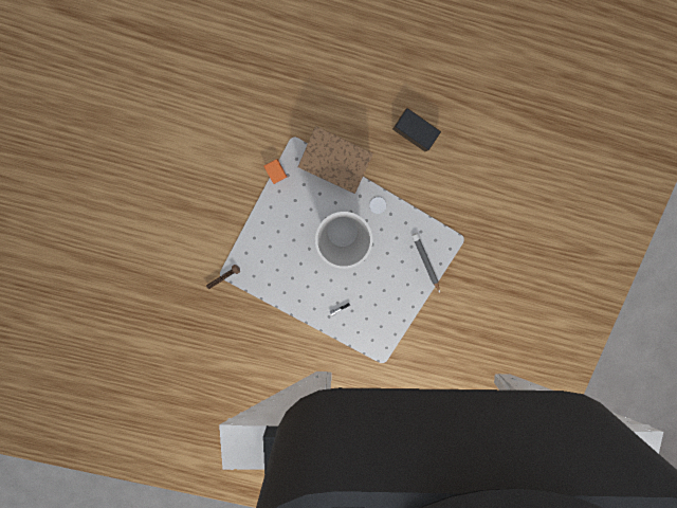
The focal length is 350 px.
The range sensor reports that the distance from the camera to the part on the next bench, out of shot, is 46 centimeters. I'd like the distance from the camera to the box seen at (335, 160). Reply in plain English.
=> The depth of the box seen at (335, 160) is 45.8 centimeters.
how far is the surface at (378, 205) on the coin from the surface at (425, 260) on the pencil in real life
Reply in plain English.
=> Measured point to point, the surface at (425, 260) on the pencil and the surface at (378, 205) on the coin are 10.7 centimeters apart.
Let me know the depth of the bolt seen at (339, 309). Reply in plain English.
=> Seen from the camera, the bolt seen at (339, 309) lies at a depth of 53.5 centimeters.
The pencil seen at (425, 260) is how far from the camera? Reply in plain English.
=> Seen from the camera, the pencil seen at (425, 260) lies at a depth of 52.1 centimeters.
